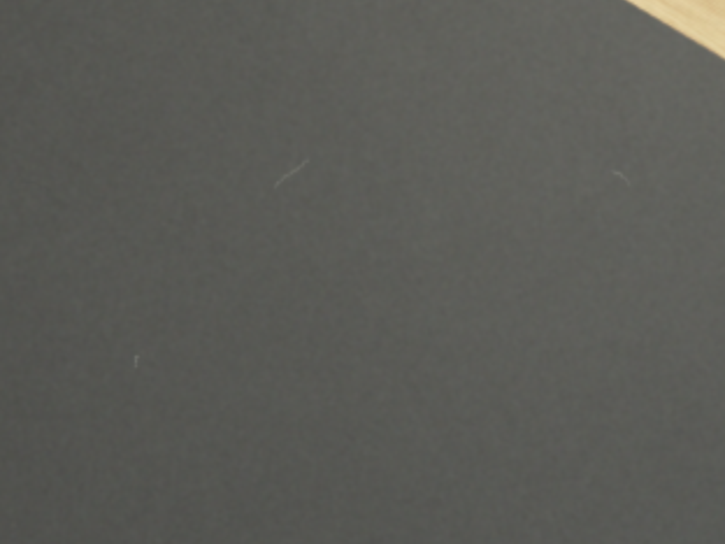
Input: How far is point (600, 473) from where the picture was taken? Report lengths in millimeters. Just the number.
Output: 196
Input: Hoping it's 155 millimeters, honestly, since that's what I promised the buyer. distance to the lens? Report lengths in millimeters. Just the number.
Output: 196
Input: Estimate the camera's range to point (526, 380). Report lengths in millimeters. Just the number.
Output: 202
